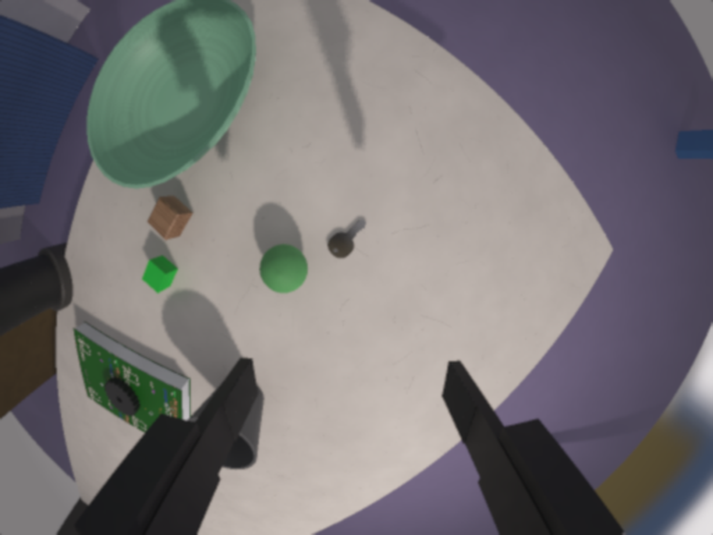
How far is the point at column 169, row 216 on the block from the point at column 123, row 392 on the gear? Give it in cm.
About 23 centimetres
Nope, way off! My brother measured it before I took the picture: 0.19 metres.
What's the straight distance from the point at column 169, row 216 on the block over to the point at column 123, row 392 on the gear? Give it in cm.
19 centimetres
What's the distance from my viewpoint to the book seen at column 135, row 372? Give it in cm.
About 19.2 centimetres
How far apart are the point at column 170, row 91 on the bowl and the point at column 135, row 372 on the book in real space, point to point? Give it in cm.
About 25.3 centimetres
